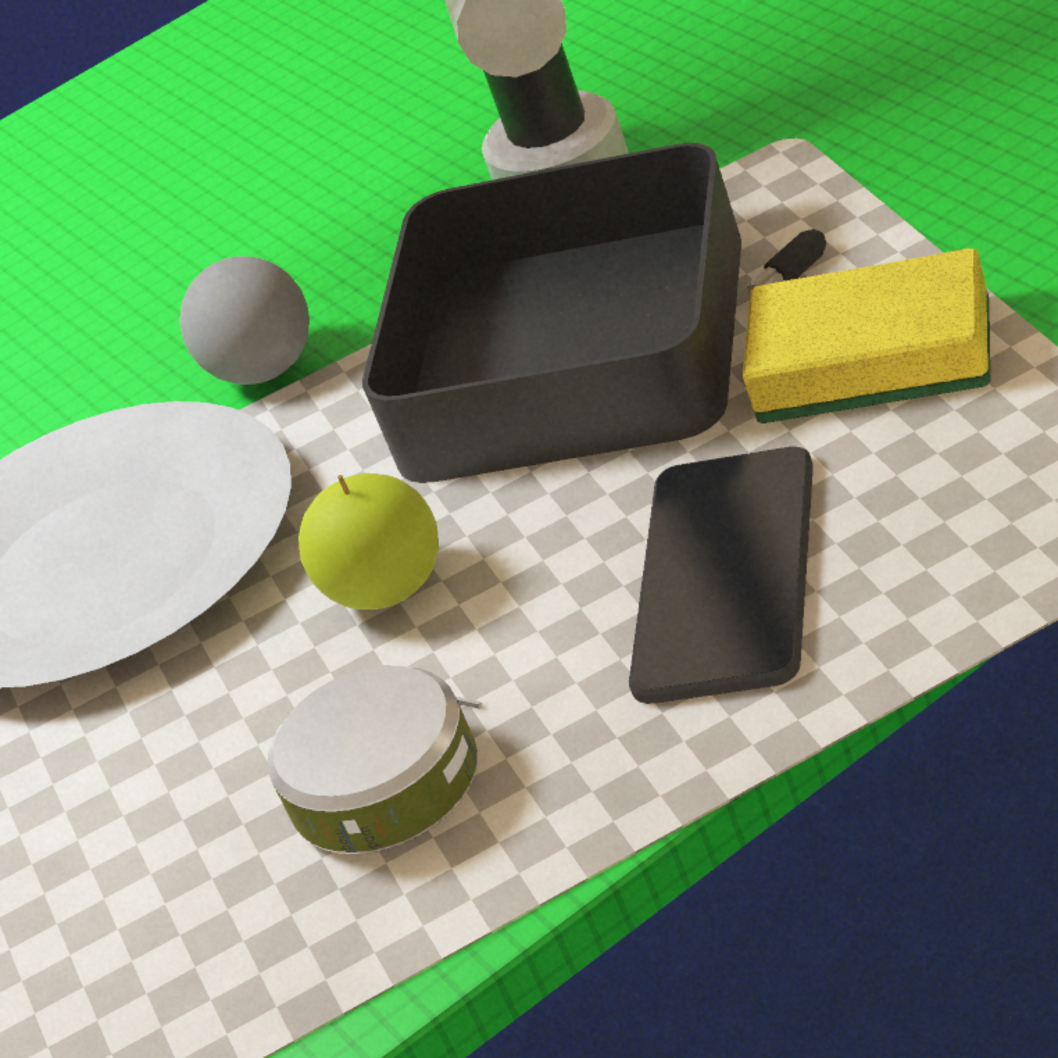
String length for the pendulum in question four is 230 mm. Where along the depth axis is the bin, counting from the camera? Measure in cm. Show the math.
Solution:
Real size ≈ 18.6 cm
Edges: (371, 345), (737, 281)
Size in pixels = √((737 − 371)² + (345 − 281)²) = 372 px
Focal length ≈ 2760 px
Distance from the camera = focal length × real size / size in pixels = 2760 × 18.6 / 372 = 138.0 cm
